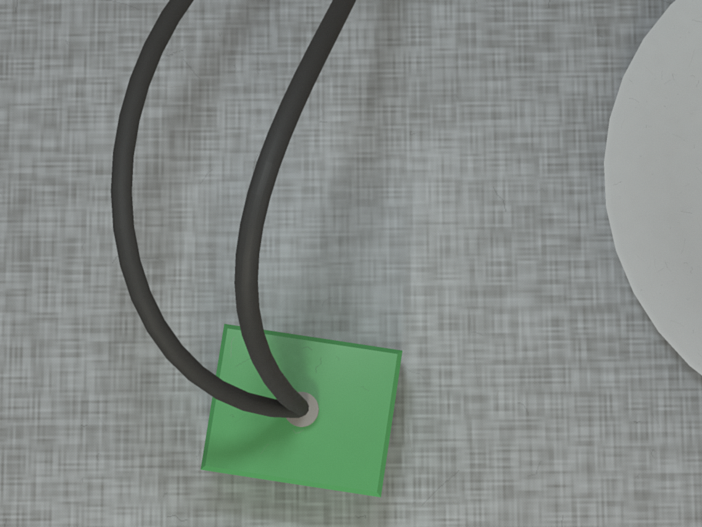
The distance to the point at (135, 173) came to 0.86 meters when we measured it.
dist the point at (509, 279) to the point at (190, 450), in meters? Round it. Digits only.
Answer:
0.2
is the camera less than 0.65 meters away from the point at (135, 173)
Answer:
No.
